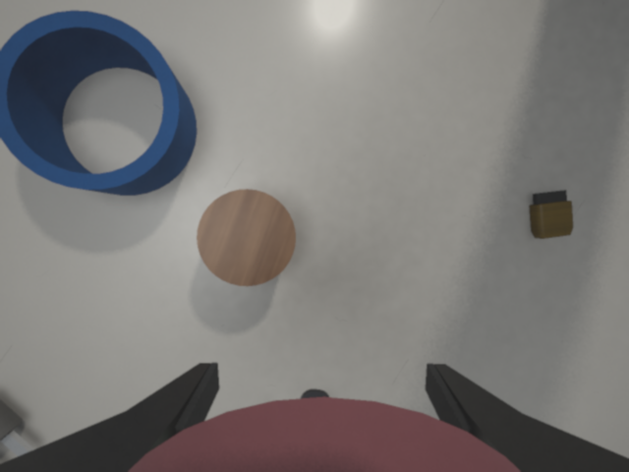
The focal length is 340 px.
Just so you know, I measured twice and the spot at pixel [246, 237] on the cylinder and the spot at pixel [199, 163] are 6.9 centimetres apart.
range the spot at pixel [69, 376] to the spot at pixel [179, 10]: 22.7 centimetres.
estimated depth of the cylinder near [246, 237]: 16.7 centimetres.
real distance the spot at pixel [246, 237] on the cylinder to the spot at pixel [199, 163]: 6.9 centimetres.
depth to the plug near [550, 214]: 22.8 centimetres.
